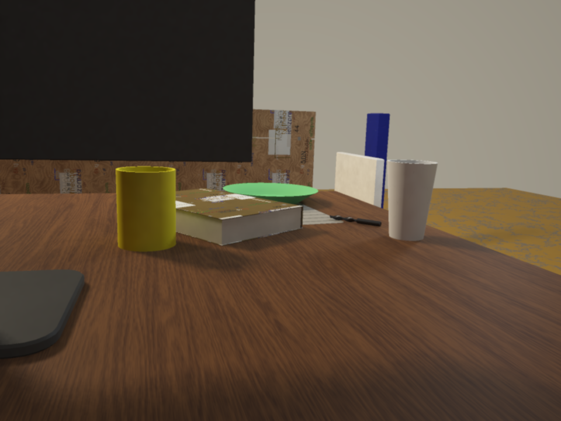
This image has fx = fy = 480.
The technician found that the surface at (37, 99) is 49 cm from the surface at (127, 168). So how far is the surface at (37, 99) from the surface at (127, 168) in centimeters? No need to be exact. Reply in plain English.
From what you told me, 49 cm.
